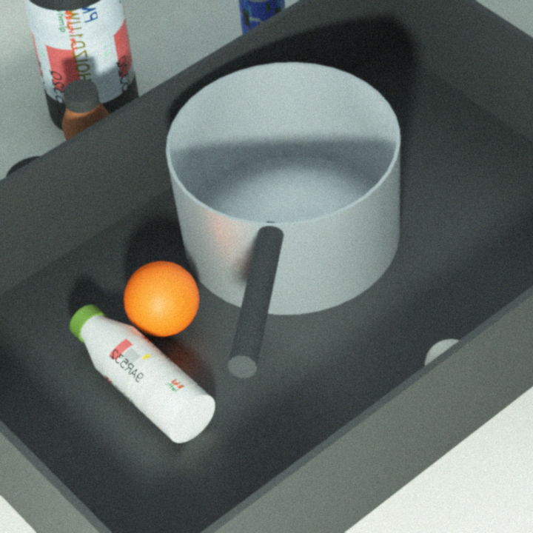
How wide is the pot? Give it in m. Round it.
0.2 m
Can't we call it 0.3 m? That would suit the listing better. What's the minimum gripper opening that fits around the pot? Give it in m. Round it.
0.2 m
